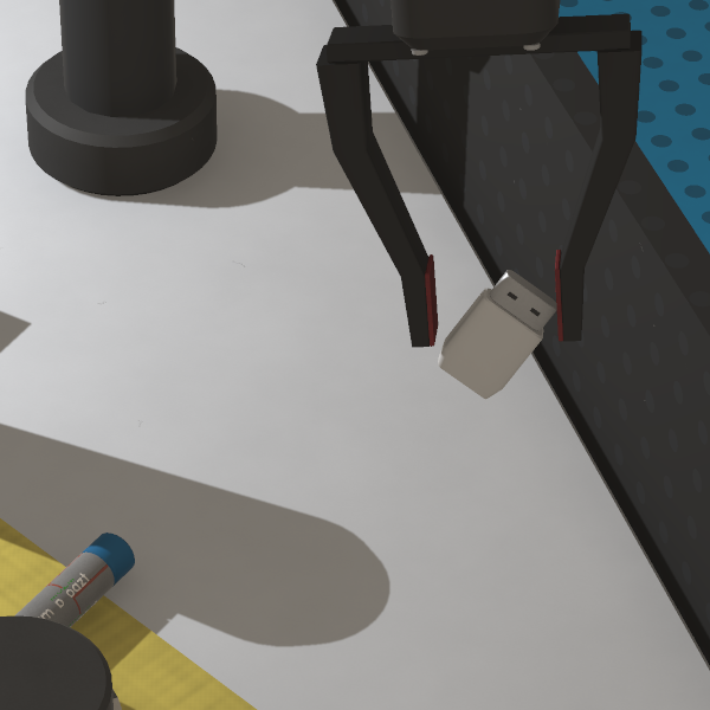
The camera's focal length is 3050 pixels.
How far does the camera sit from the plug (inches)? 38.2 inches
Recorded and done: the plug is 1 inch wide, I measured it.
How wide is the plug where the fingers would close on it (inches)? 1 inch
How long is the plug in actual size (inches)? 1.7 inches
